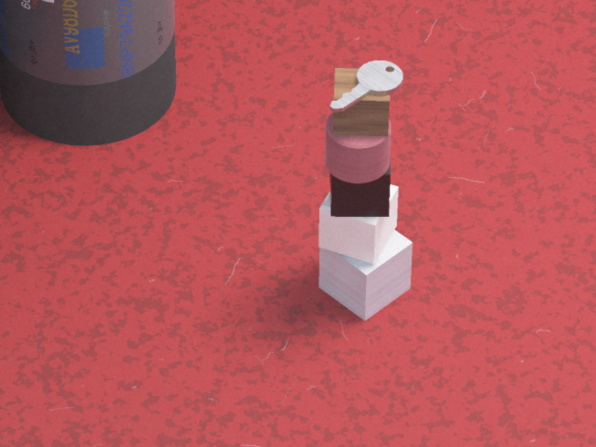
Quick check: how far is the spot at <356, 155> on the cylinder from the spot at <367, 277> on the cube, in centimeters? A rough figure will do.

7 centimeters.

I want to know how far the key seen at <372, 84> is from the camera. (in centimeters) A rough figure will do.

133 centimeters.

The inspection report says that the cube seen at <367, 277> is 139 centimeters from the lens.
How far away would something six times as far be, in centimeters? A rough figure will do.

834 centimeters.

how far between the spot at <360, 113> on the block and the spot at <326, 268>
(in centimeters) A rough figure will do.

11 centimeters.

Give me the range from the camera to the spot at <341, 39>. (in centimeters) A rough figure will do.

155 centimeters.

